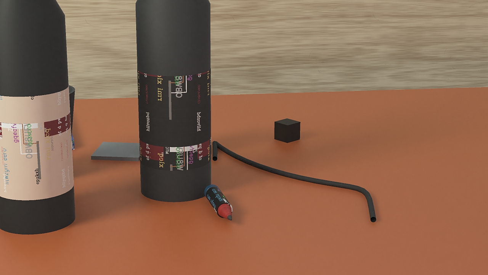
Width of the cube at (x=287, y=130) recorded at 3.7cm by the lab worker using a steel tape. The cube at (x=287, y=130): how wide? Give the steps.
True size = 3.7 cm, as given
Answer: 3.7 cm
